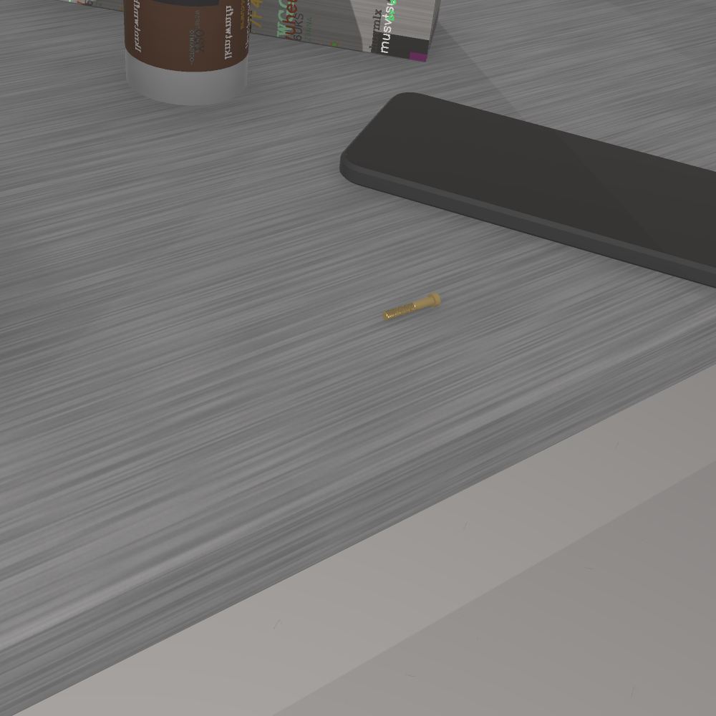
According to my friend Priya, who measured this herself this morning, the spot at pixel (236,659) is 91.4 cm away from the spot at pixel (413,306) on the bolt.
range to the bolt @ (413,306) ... 30.8 cm
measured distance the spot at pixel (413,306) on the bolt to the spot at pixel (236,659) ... 91.4 cm
